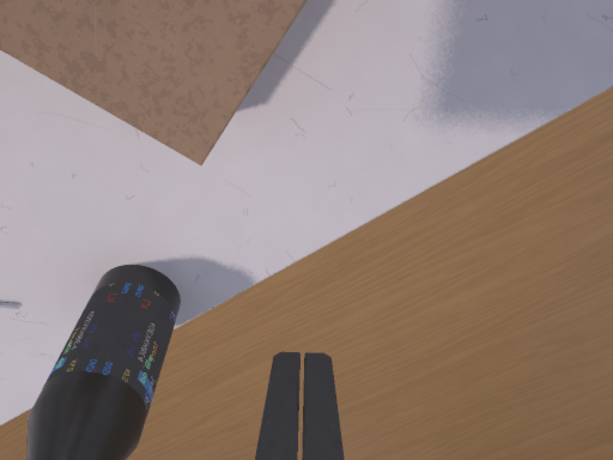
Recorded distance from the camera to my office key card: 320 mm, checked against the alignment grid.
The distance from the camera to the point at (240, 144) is 234 mm.
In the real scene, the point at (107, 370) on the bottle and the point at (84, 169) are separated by 93 mm, point to point.
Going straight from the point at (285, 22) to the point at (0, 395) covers 308 mm.
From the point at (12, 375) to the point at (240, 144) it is 218 mm.
